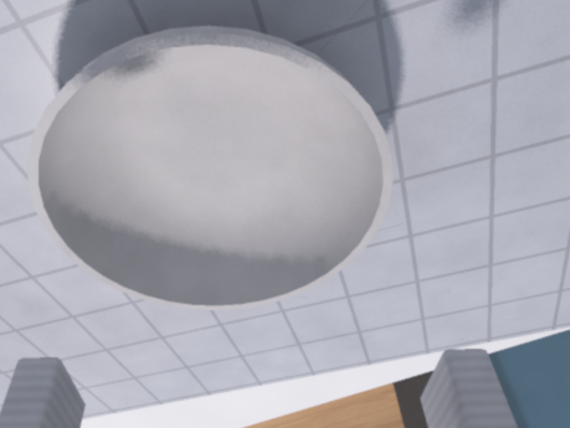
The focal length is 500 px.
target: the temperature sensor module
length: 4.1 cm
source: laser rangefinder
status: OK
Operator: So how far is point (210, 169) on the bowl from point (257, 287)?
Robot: 5.1 cm.
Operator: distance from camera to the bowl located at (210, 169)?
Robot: 18.4 cm.
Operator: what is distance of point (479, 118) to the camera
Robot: 18.5 cm.
